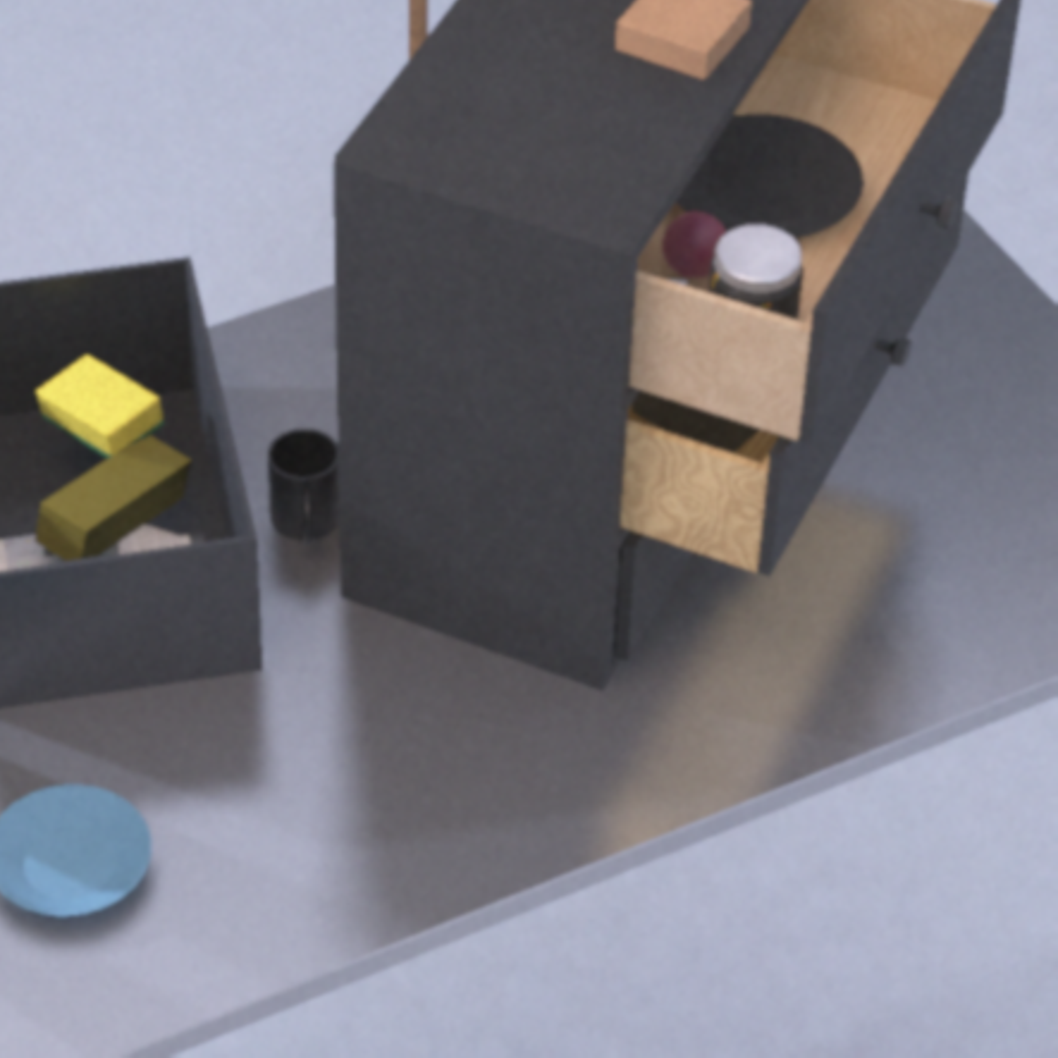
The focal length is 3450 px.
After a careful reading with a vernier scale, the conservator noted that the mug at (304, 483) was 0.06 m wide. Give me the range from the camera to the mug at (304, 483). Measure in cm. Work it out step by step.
Real size ~ 6.0 cm (given)
Endpoints: (268, 486), (337, 486)
Size in the image = 337 - 268 = 69 px
Distance = focal length * real size / size in the image = 3450 * 6.0 / 69 = 300.0 cm
